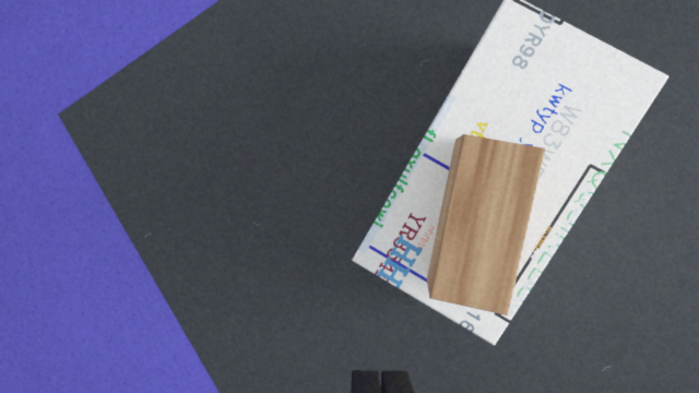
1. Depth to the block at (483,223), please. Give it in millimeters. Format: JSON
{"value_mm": 153}
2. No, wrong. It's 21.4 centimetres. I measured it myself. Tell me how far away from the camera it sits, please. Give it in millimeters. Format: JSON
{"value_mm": 214}
